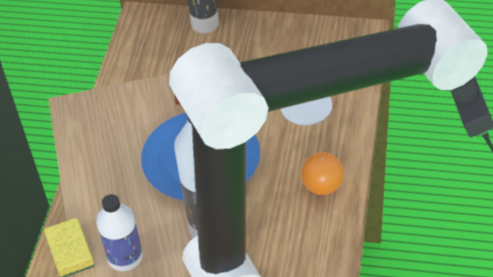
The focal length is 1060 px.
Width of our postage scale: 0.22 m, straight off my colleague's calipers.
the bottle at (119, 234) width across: 0.06 m
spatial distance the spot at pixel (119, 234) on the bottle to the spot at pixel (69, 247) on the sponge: 0.14 m
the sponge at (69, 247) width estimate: 0.06 m
